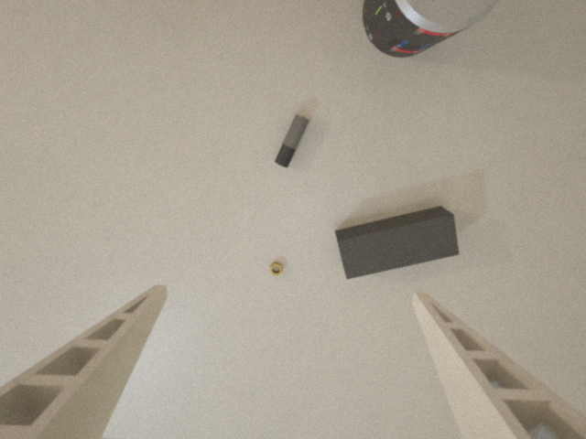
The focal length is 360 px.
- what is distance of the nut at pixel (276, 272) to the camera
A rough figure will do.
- roughly 39 cm
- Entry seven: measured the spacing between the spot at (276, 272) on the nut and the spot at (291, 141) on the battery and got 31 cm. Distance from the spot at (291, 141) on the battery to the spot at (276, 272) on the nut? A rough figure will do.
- 31 cm
